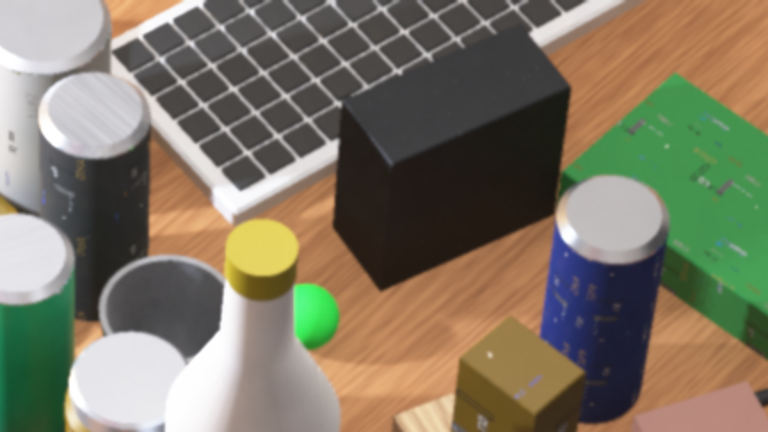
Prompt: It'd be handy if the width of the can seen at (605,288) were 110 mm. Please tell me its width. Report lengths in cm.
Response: 5 centimetres

